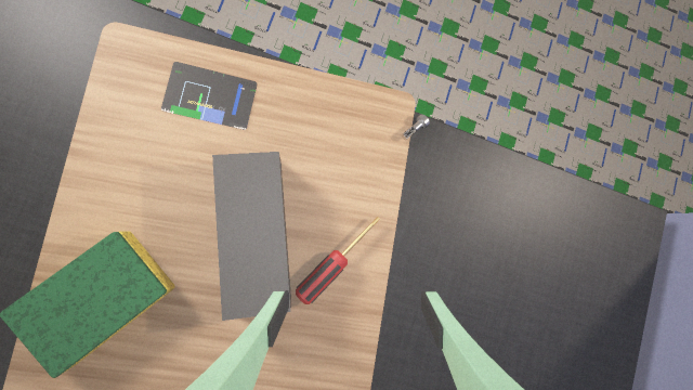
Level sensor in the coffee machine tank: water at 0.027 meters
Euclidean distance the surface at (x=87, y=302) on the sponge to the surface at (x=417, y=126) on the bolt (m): 0.355
